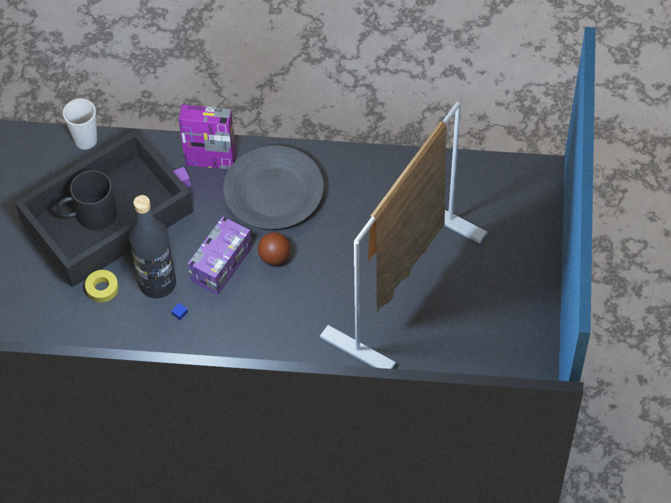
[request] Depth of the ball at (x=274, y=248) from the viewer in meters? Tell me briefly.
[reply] It's roughly 3.63 m from the lens.
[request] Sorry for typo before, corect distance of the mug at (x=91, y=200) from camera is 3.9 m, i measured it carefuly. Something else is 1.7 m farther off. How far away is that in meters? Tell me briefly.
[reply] Going by the figure you gave, it's 5.6 m.
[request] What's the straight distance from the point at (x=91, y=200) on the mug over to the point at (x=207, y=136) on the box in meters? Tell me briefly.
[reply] It comes to 0.3 m.
